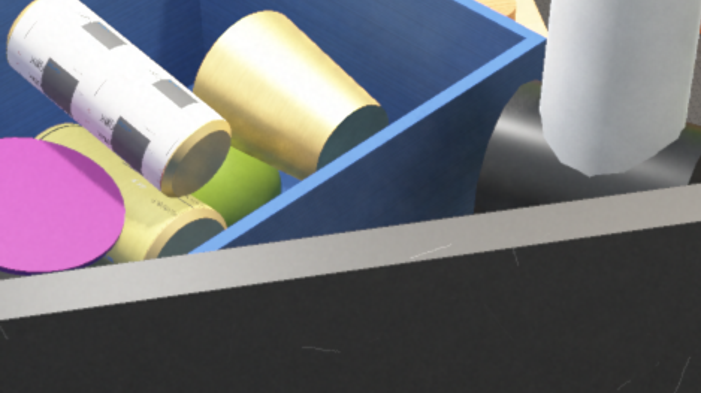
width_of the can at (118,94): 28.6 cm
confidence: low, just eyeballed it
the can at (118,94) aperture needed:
5.1 cm.
